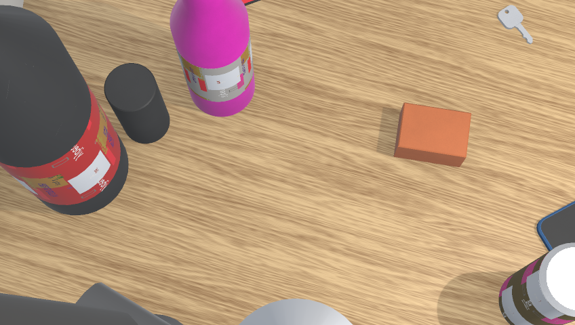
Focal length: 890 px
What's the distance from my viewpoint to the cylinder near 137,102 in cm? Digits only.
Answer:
70.9
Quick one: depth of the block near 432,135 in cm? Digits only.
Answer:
75.9
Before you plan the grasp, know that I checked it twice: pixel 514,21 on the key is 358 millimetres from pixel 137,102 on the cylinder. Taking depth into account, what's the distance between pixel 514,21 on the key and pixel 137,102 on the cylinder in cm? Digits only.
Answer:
35.8
